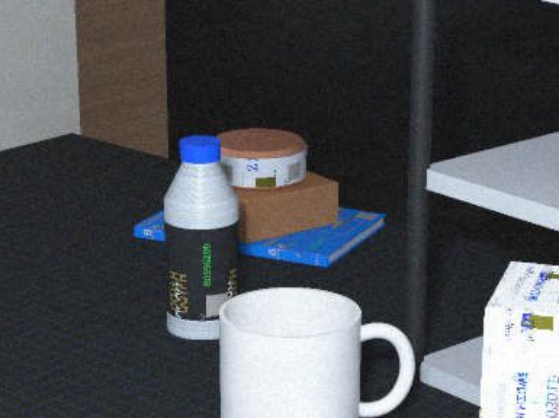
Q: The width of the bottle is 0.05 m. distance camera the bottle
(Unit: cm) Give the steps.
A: Actual size = 5.0 cm, as given
Edge pixels: (164, 237), (238, 237)
Apparent size = 238 - 164 = 74 px
Focal length ~ 1730 px
Distance = focal length * actual size / apparent size = 1730 * 5.0 / 74 = 116.9 cm
